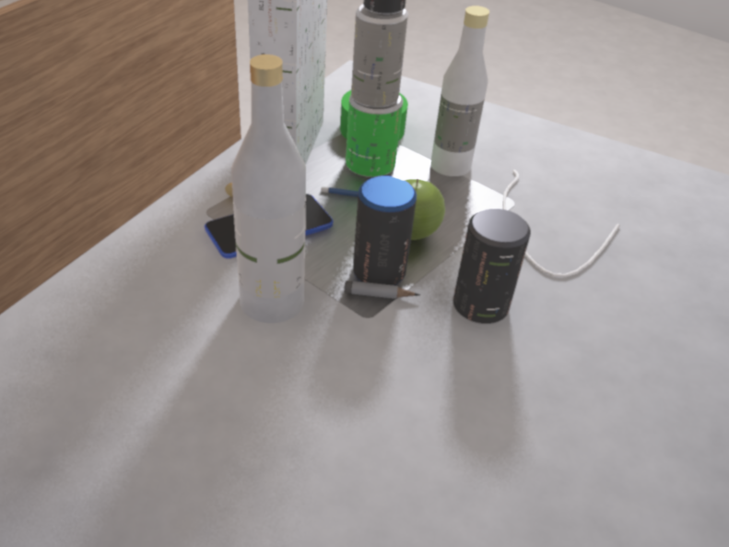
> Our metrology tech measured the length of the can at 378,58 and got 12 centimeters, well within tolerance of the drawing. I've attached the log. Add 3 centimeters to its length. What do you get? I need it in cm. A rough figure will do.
15 centimeters.
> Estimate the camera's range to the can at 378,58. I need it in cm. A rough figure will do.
Around 93 centimeters.
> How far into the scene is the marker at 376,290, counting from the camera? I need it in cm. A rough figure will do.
Around 86 centimeters.
